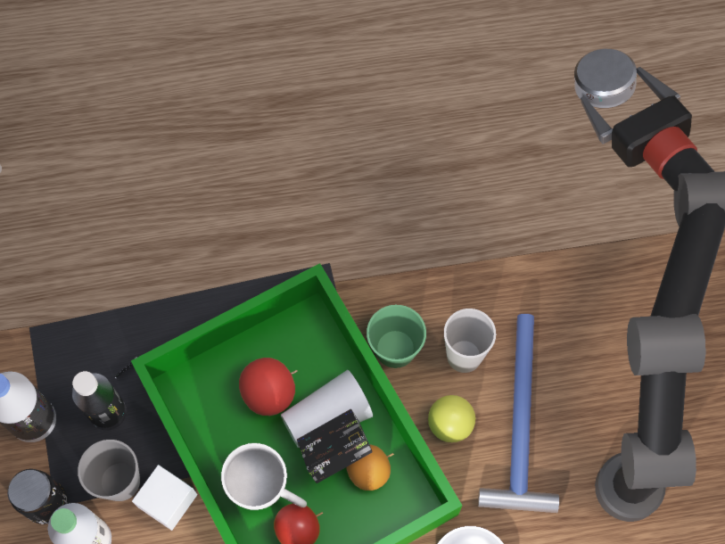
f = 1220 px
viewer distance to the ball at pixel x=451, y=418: 168 centimeters
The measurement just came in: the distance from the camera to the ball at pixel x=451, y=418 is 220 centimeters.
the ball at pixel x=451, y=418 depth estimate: 220 centimeters
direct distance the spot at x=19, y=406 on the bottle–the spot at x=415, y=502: 72 centimeters
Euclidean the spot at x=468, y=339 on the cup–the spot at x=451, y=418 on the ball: 19 centimeters
